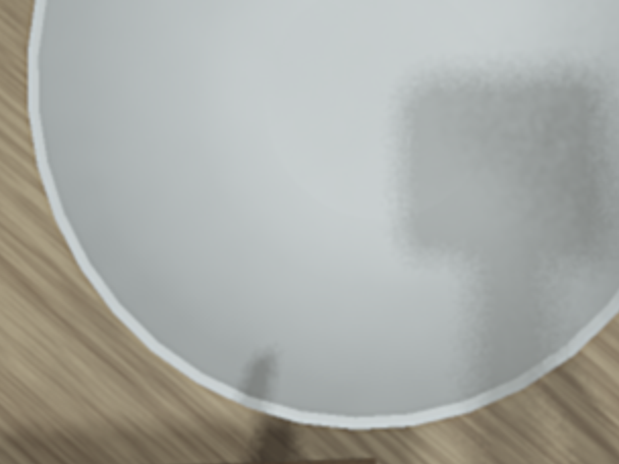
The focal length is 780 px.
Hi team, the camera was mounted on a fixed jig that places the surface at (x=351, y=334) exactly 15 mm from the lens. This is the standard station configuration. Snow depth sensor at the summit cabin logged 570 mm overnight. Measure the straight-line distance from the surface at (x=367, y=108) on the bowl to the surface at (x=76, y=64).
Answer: 86 mm.
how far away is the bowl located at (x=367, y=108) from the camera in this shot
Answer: 246 mm.
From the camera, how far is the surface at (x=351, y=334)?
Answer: About 234 mm, going by the photo. Is 15 mm a typo?
